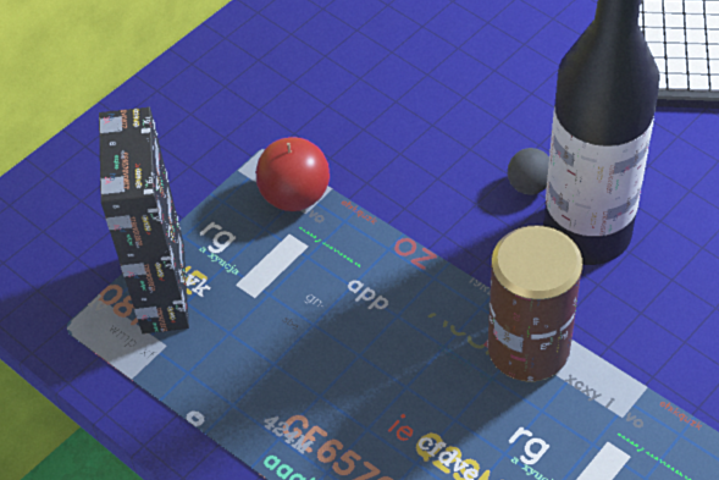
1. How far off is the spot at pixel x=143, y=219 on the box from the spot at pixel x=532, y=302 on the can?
~0.289 metres.
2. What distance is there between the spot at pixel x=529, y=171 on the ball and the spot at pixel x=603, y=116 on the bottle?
~0.169 metres.
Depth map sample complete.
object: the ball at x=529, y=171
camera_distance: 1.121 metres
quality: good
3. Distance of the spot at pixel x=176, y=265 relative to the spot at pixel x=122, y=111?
~0.118 metres.
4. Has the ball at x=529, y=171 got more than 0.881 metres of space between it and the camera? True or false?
True.
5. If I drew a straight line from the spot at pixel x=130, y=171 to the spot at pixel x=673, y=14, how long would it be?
~0.521 metres.
